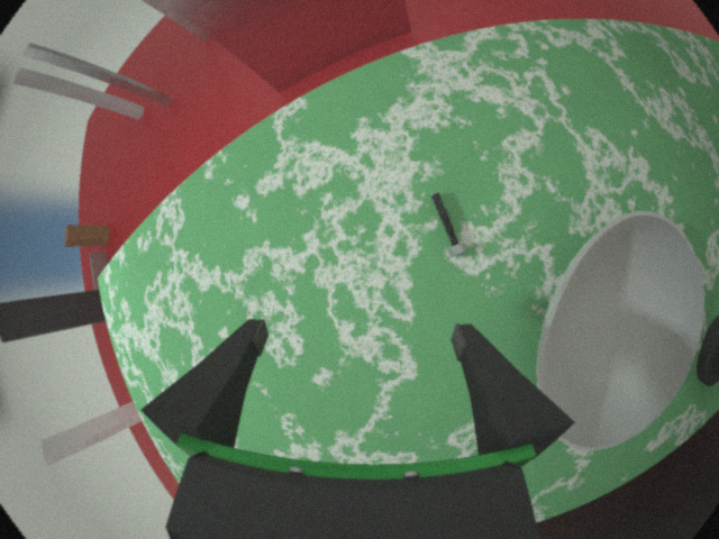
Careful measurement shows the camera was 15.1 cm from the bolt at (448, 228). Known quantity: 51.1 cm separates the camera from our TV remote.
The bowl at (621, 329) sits 12 cm from the camera.
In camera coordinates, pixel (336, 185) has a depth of 17.7 cm.
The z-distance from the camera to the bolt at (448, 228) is 15.1 cm.
